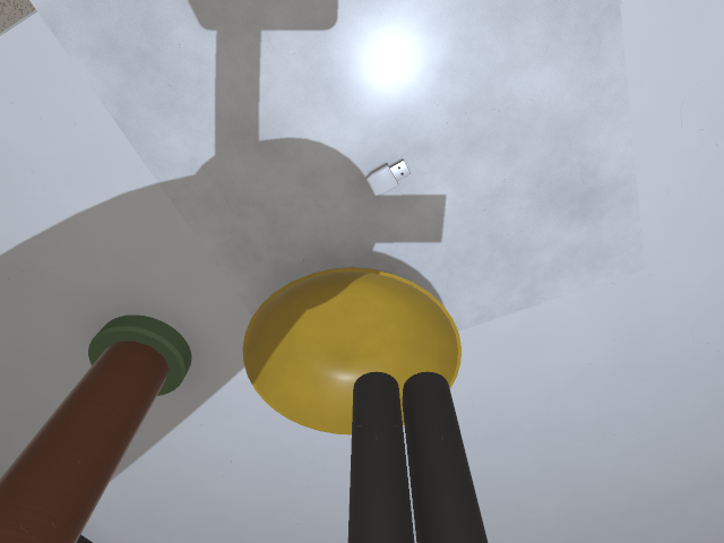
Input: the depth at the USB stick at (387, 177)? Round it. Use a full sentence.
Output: Seen from the camera, the USB stick at (387, 177) lies at a depth of 31 cm.
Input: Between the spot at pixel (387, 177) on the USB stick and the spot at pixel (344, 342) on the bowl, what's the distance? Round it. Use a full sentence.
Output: Going straight from the spot at pixel (387, 177) on the USB stick to the spot at pixel (344, 342) on the bowl covers 17 cm.
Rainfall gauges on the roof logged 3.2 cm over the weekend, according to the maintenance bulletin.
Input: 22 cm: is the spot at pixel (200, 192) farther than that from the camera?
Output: Yes
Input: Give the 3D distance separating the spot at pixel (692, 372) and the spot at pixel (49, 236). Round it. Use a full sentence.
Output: The distance from the spot at pixel (692, 372) to the spot at pixel (49, 236) is 63 cm.
